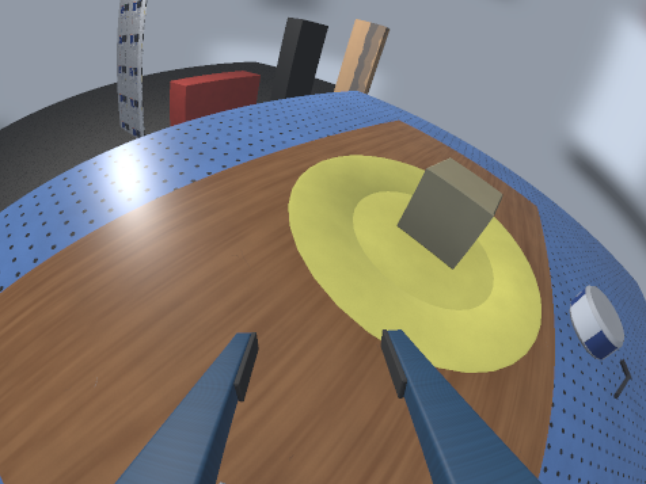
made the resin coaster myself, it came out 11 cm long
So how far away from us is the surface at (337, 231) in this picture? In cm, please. 18.7
